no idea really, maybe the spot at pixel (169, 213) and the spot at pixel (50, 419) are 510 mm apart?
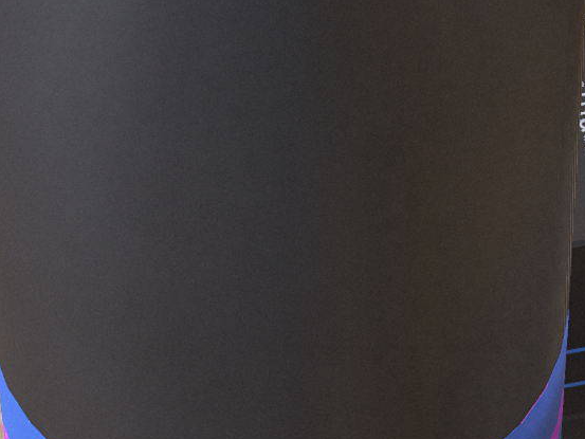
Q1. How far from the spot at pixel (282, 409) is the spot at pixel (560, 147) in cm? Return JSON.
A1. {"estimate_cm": 5.3}

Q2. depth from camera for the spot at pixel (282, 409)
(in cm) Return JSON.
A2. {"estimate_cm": 46.8}

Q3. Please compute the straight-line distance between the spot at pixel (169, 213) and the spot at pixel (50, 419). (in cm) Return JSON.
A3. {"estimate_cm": 6.3}

